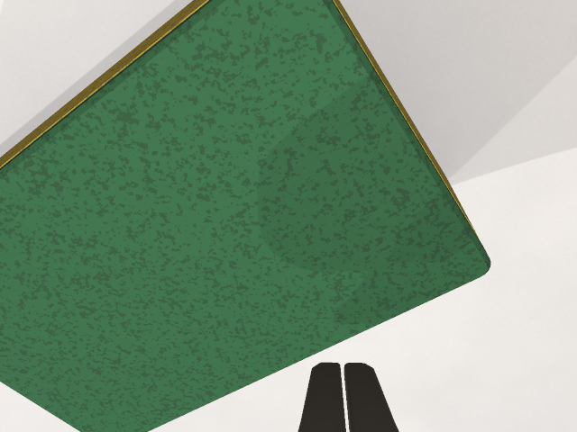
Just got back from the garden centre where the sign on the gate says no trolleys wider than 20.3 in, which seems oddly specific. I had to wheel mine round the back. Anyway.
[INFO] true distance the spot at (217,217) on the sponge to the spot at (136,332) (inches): 1.4
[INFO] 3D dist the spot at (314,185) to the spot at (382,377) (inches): 4.1
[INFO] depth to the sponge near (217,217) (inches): 3.5
